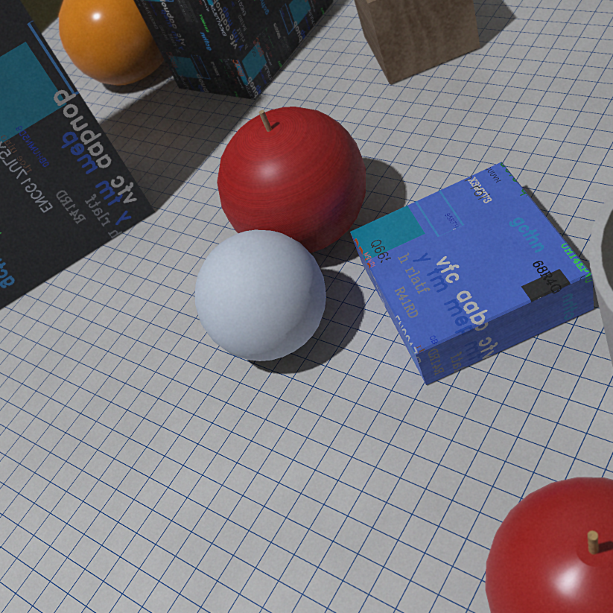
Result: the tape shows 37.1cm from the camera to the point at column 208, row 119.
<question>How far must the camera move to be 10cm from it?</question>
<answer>27.1cm</answer>
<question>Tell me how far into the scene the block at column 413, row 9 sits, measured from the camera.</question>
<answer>32.2cm</answer>
